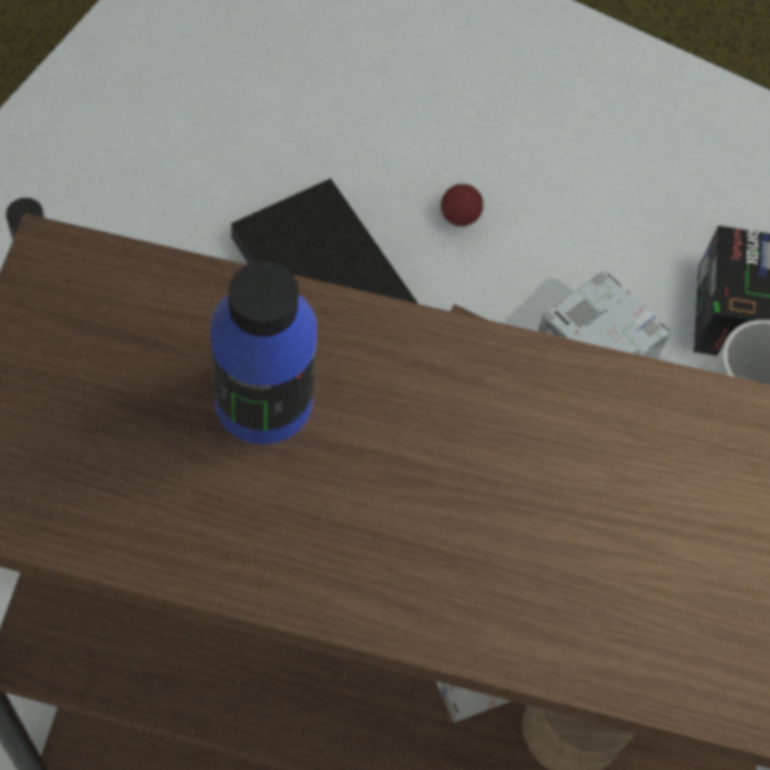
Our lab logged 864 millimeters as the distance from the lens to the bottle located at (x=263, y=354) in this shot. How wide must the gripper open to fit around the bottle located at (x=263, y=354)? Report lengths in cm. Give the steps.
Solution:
Depth = 86.4 cm (from the question)
Endpoints: (212, 352), (314, 352)
Apparent size = 314 - 212 = 102 px
Focal length ≈ 1460 px
Actual size = depth · apparent size / focal length = 86.4 · 102 / 1460 = 6.0 cm
